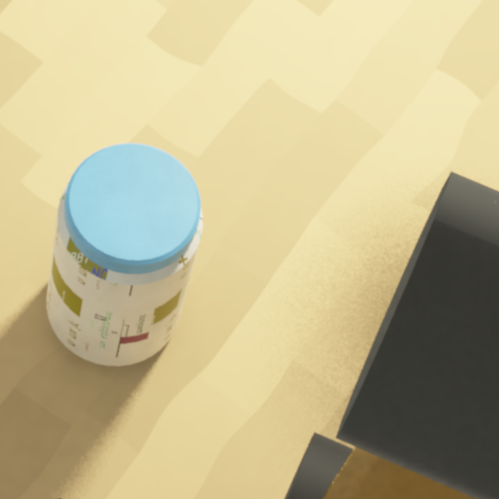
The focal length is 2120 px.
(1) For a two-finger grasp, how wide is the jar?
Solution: 2.9 in
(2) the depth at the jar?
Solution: 42.8 in
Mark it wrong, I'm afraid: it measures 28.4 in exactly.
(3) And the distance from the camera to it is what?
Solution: 28.4 in
